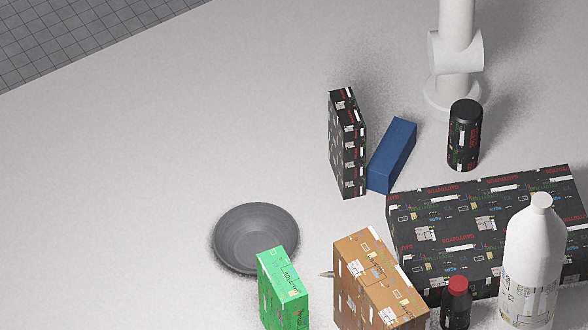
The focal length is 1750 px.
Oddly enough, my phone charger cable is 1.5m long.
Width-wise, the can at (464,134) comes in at 0.05m.
